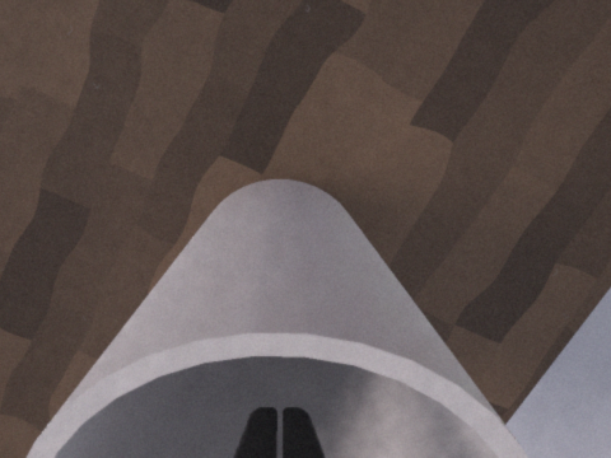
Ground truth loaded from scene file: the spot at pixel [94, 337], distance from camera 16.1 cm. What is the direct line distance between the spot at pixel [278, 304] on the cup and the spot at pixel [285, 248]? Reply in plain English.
Straight-line distance, the spot at pixel [278, 304] on the cup to the spot at pixel [285, 248]: 2.2 cm.
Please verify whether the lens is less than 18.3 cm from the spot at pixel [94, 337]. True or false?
True
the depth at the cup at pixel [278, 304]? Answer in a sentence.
The camera is separated from the cup at pixel [278, 304] by 6.4 cm.
